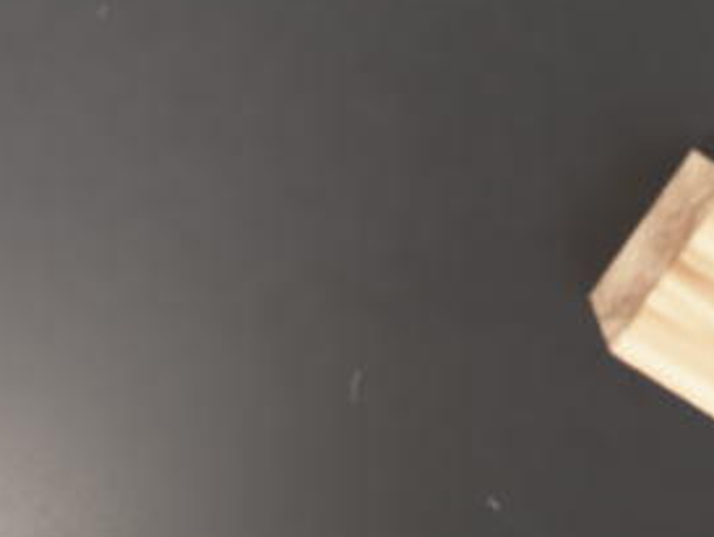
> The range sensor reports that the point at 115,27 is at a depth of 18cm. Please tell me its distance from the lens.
18cm
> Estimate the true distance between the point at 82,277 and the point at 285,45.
5.3cm
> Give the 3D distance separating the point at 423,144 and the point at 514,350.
3.9cm
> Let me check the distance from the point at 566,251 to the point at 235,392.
6.3cm
